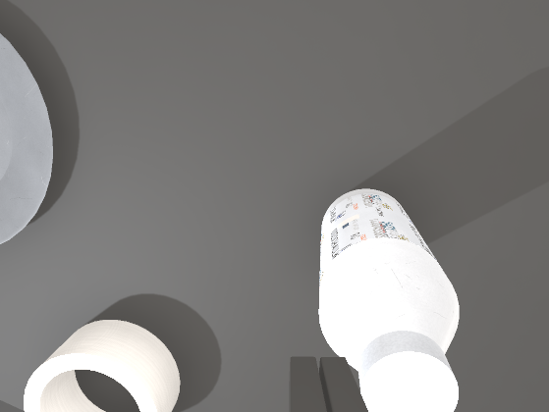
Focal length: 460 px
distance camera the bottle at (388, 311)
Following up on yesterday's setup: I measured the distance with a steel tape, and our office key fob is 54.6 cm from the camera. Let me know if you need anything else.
16.8 cm

